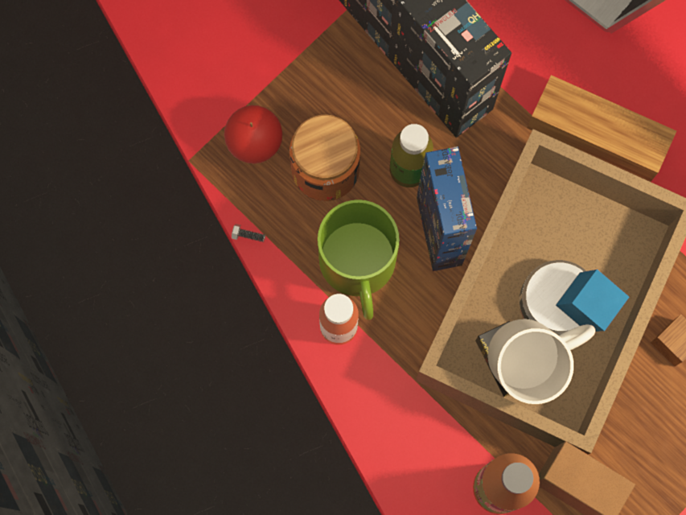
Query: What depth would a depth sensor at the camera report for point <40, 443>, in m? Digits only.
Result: 1.72
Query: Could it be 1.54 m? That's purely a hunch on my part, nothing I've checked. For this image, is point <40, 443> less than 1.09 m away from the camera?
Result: no
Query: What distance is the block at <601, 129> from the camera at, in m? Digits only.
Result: 1.59
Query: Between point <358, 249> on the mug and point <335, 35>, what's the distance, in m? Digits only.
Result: 0.26
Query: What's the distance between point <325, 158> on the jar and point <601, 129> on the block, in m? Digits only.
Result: 0.32
